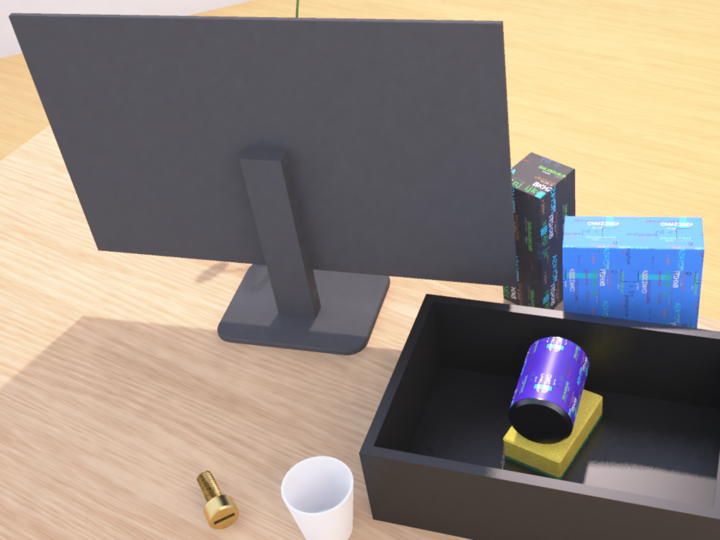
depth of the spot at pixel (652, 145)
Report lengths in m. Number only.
2.78
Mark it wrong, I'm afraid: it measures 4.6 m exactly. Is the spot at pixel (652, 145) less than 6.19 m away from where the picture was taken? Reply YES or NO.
YES
